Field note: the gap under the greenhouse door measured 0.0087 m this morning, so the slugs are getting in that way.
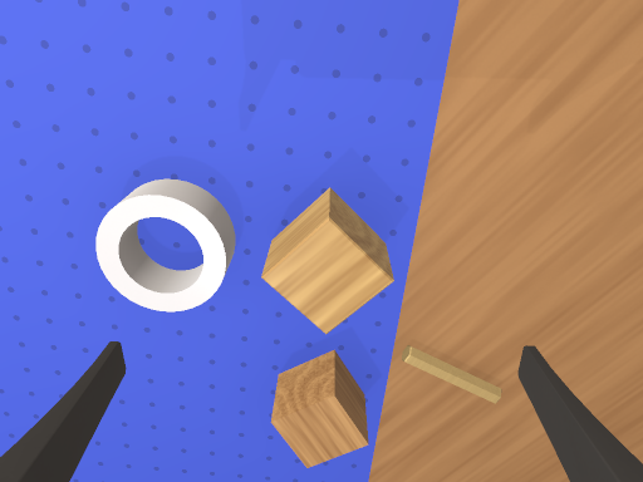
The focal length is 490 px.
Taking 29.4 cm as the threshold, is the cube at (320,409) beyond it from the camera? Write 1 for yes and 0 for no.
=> 0
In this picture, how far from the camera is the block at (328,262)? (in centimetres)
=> 16.6
